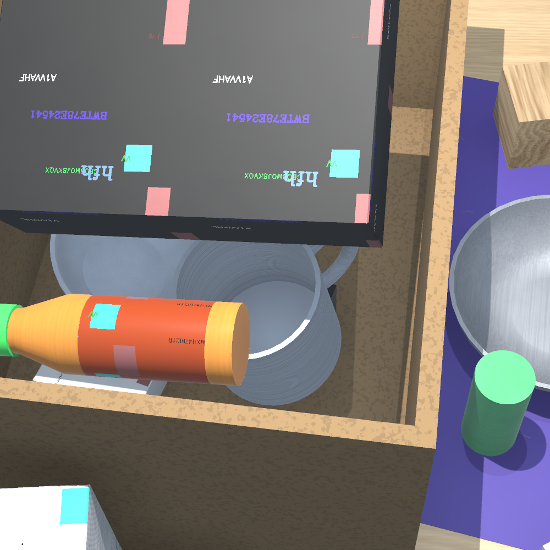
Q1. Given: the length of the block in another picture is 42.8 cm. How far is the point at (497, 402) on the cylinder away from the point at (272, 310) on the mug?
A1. 16.6 cm.

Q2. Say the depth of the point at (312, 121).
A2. 56.6 cm.

